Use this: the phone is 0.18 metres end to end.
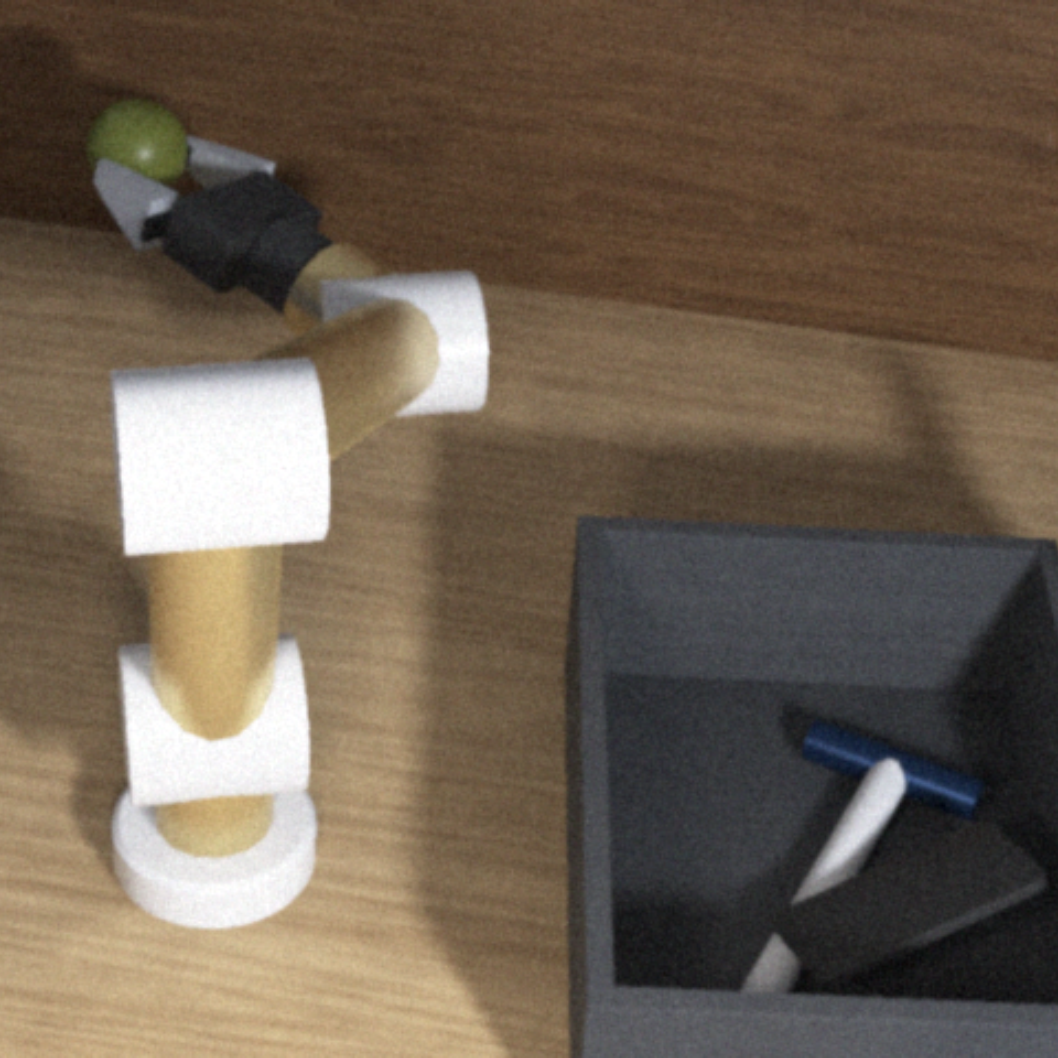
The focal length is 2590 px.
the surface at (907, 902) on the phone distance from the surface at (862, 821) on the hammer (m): 0.12
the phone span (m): 0.18
